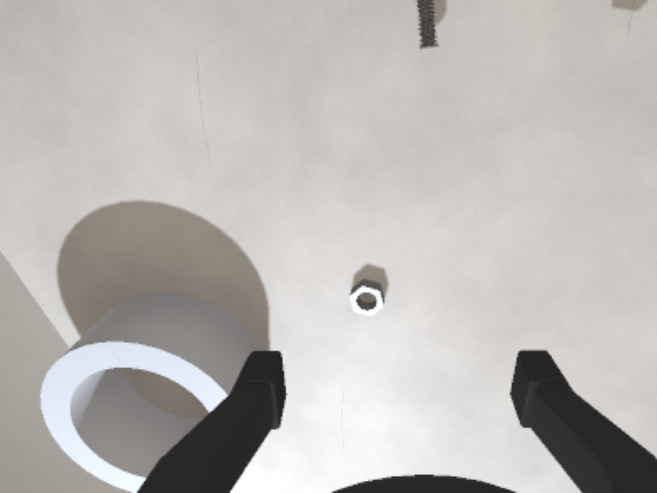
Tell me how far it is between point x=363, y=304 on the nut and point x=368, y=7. About 13.9 cm.
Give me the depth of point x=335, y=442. About 31.1 cm.
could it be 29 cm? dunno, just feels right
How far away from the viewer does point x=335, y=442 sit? About 31.1 cm.
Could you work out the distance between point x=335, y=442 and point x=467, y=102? About 21.6 cm.
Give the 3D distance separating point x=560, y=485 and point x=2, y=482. About 155.3 cm.
